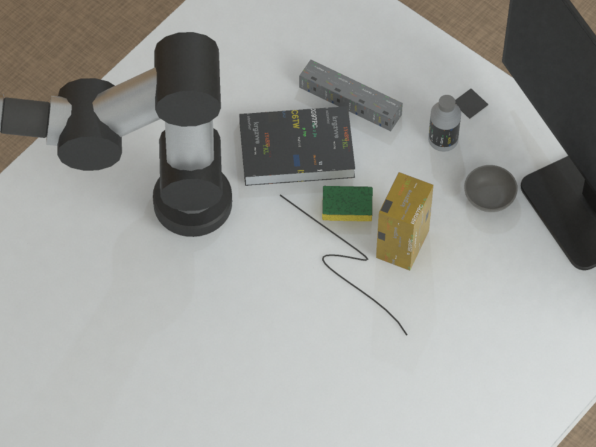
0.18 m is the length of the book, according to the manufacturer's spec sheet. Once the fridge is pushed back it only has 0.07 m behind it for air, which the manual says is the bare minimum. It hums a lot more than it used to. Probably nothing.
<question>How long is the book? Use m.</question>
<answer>The longest visible dimension of the book is 0.18 m.</answer>
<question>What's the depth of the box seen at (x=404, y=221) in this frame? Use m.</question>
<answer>In camera coordinates, the box seen at (x=404, y=221) has a depth of 3.76 m.</answer>
